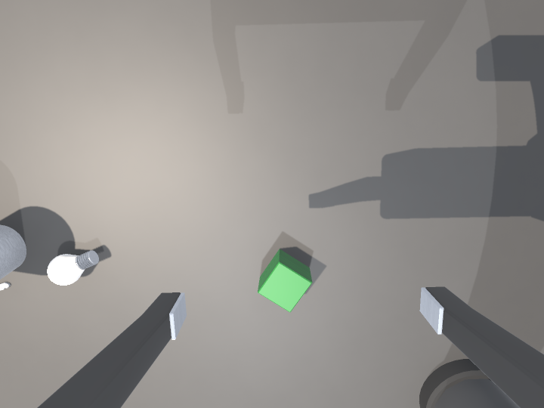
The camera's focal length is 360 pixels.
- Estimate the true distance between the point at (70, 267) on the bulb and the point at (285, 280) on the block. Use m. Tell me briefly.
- About 0.193 m.
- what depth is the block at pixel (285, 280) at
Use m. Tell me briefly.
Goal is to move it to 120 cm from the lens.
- Close to 0.306 m.
